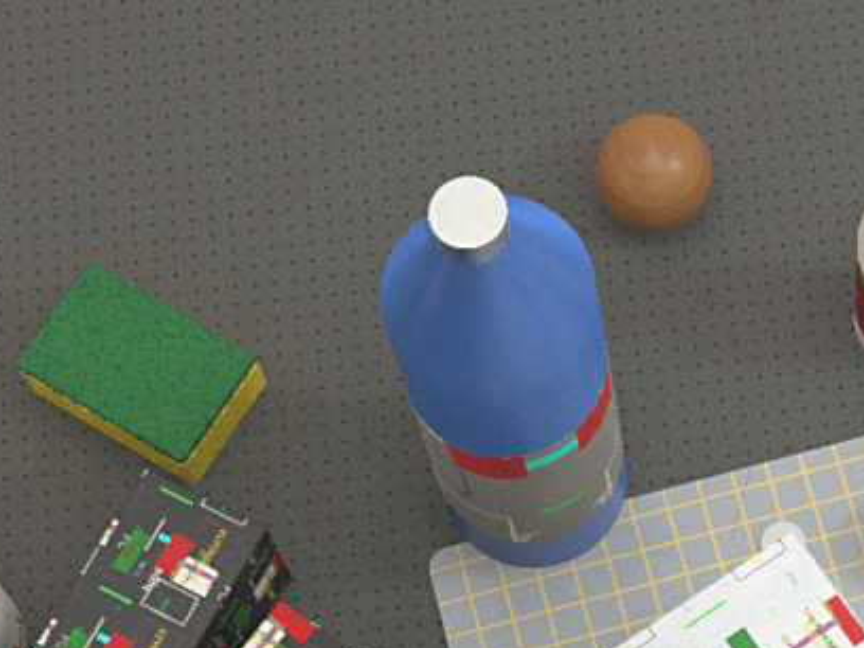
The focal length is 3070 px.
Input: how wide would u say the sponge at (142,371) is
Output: Roughly 0.07 m.
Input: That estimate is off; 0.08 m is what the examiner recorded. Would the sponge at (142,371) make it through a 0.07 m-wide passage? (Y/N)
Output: N.
